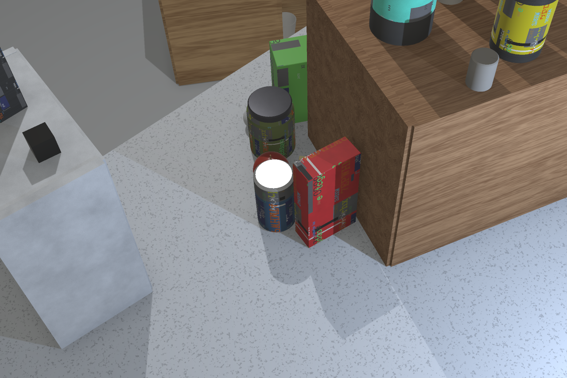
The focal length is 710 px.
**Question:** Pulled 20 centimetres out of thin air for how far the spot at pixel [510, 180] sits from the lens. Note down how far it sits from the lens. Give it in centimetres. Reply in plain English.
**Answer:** The camera sees the spot at pixel [510, 180] at a depth of 108.6 centimetres.

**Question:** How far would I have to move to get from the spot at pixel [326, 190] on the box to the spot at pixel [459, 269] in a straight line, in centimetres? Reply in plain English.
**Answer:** A straight line from the spot at pixel [326, 190] on the box to the spot at pixel [459, 269] would be 26.1 centimetres long.

